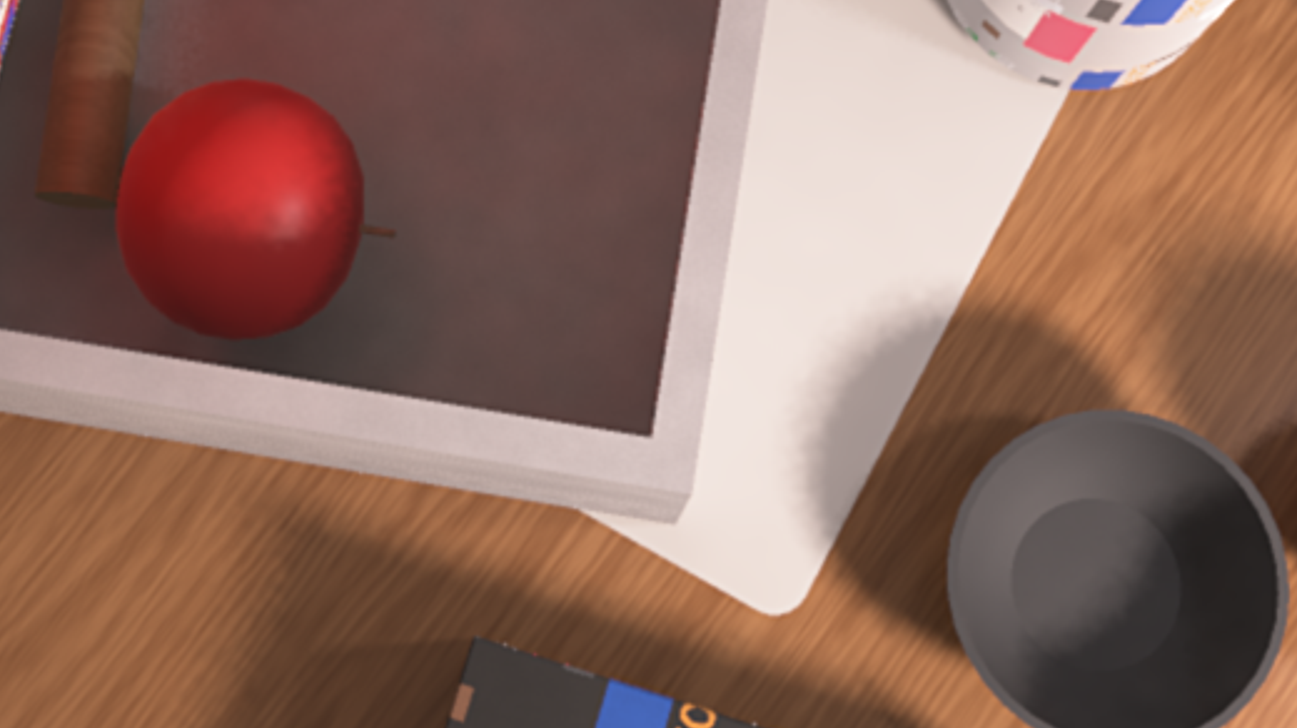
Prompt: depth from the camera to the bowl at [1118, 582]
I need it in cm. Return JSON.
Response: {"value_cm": 65.8}

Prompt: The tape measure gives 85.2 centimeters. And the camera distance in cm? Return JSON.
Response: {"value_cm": 85.2}

